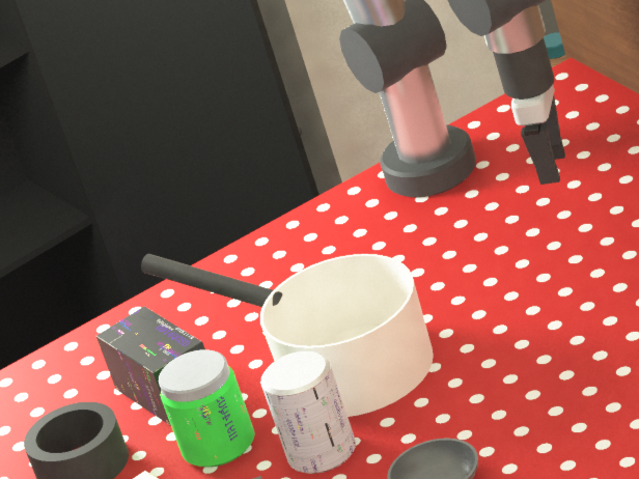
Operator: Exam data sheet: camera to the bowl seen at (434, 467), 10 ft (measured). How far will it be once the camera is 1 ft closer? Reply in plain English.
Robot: Going by the figure you gave, it's 9 ft.
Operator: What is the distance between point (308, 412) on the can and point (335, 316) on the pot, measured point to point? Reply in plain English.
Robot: Taking depth into account, point (308, 412) on the can and point (335, 316) on the pot are 0.8 ft apart.
